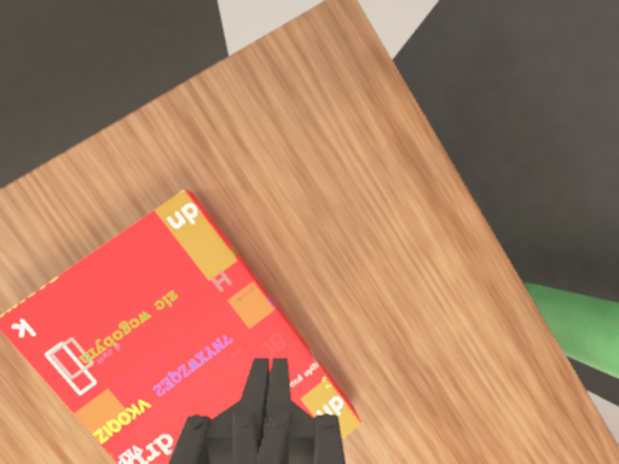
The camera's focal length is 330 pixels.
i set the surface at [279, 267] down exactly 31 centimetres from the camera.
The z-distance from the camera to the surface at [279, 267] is 31 centimetres.
